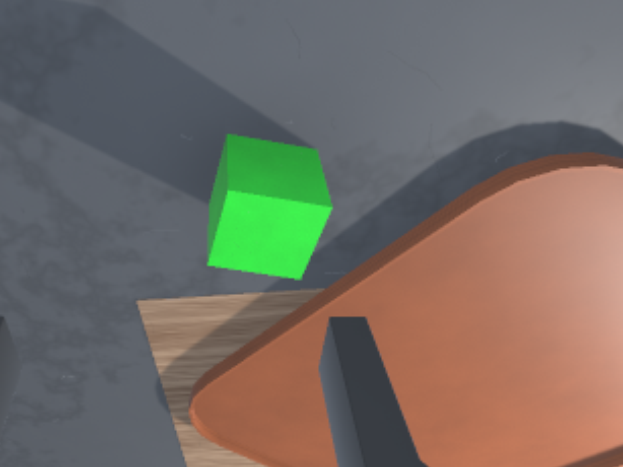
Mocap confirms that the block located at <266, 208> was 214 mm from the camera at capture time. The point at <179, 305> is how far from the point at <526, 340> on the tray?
Around 214 mm.
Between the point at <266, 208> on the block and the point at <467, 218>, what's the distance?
Around 119 mm.
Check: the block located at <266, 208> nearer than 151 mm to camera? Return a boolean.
False
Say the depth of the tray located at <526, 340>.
Around 363 mm.
